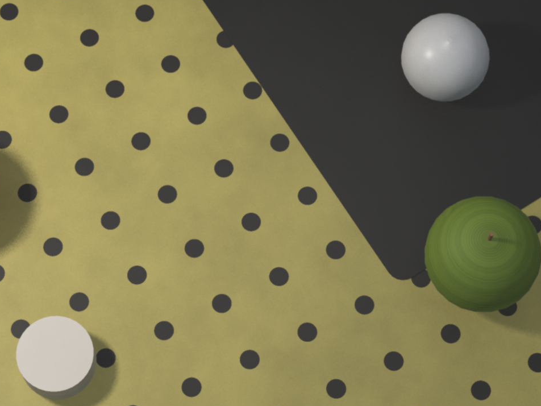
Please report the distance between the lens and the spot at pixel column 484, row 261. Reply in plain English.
The scene depth at the spot at pixel column 484, row 261 is 113.3cm.
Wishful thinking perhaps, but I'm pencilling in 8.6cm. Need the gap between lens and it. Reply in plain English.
The spot at pixel column 484, row 261 has a depth from the camera of 113.3cm.
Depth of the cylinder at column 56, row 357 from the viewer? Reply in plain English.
The cylinder at column 56, row 357 sits 115.5cm from the camera.
